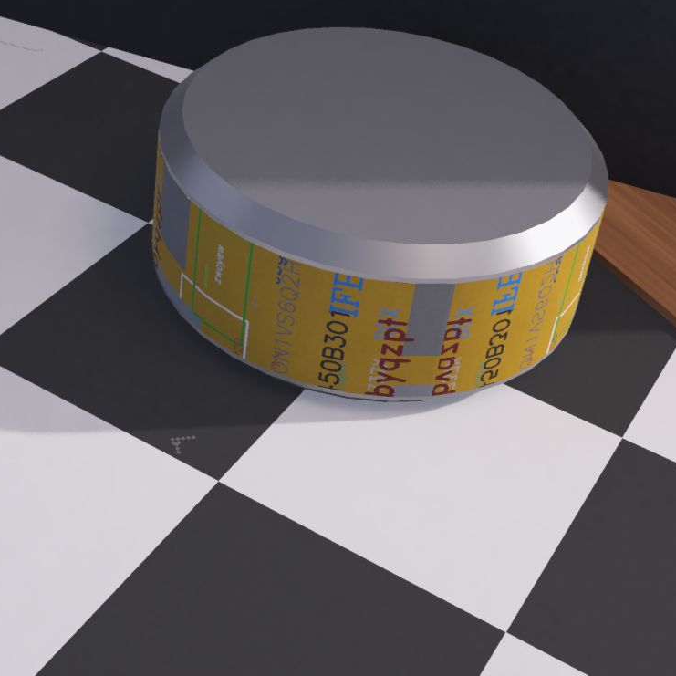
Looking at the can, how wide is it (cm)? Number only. 8
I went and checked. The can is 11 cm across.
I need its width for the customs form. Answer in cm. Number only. 11
